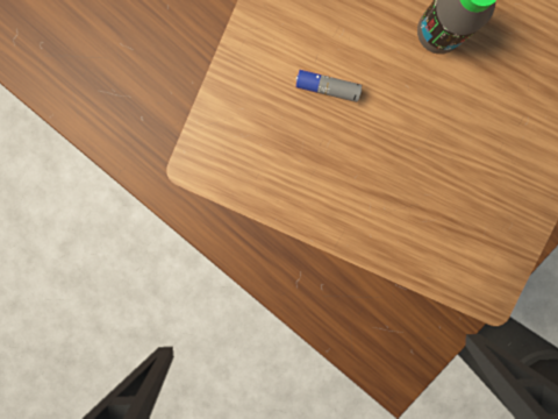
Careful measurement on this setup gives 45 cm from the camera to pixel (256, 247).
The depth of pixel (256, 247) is 45 cm.
